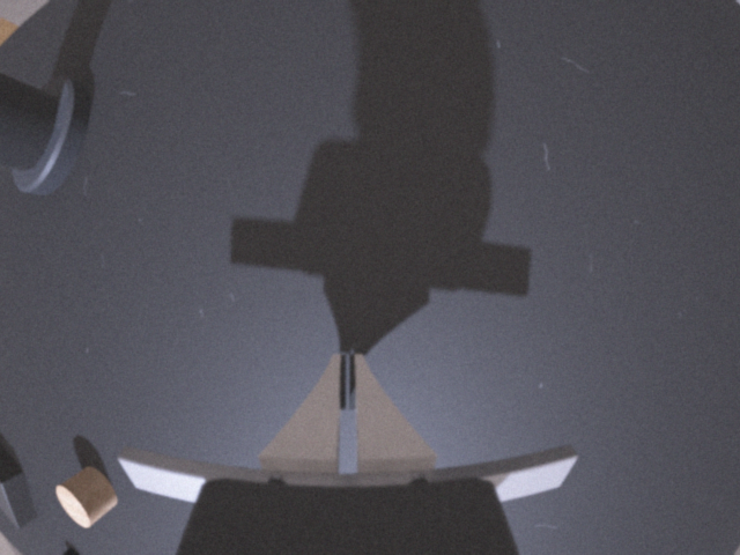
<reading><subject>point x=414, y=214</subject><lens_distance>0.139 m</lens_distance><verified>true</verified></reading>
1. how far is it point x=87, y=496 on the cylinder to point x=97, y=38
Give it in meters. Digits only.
0.346
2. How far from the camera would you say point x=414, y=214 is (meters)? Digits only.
0.139
